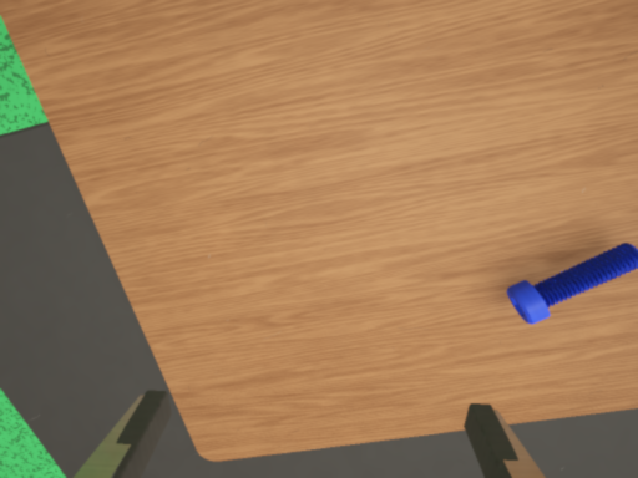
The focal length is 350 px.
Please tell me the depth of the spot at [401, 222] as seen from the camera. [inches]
~8.3 inches
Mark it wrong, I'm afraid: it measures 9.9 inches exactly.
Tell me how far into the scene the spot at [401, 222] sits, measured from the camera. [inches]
9.9 inches
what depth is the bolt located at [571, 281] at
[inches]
~9.7 inches
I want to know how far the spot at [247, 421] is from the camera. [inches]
~12.8 inches
